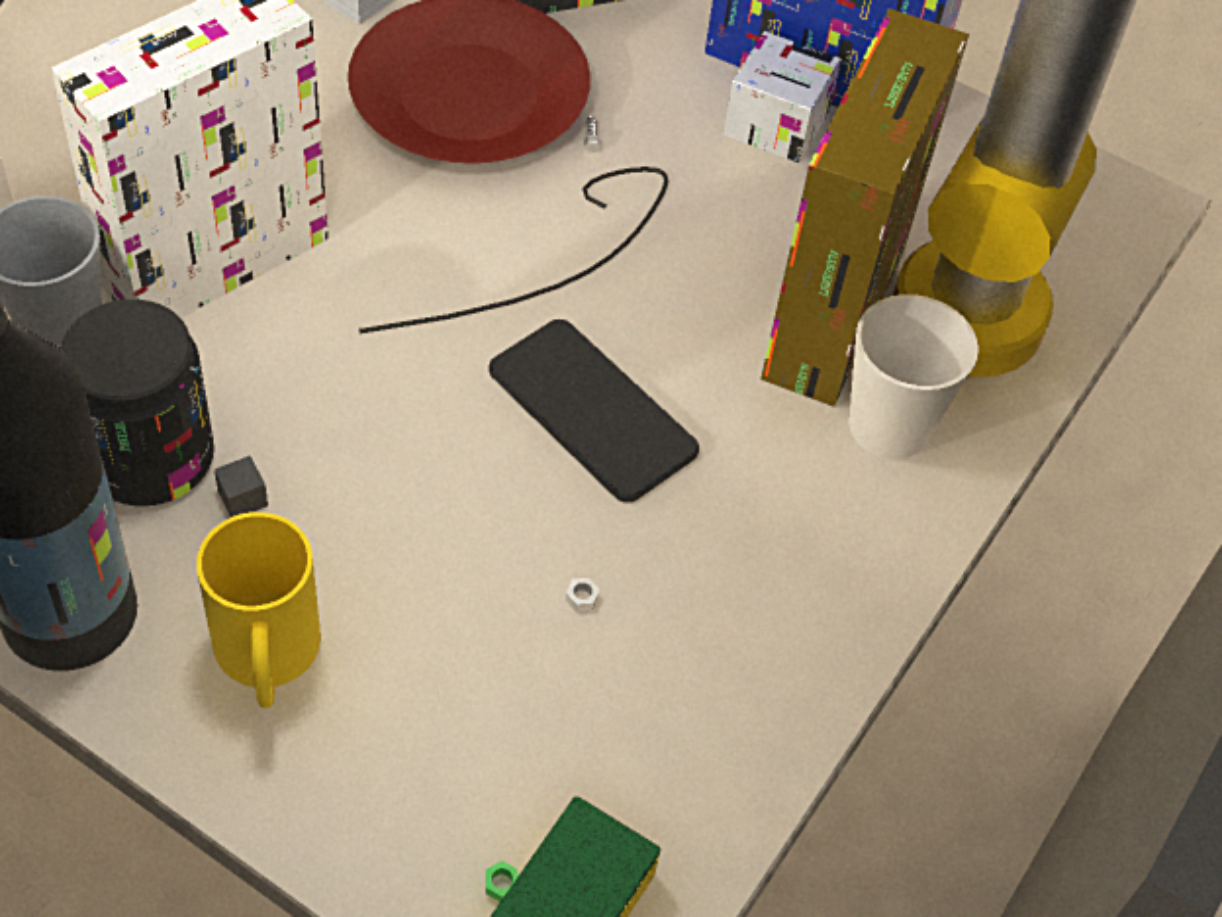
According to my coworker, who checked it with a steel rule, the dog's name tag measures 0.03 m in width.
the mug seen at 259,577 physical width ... 0.066 m
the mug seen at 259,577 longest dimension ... 0.111 m
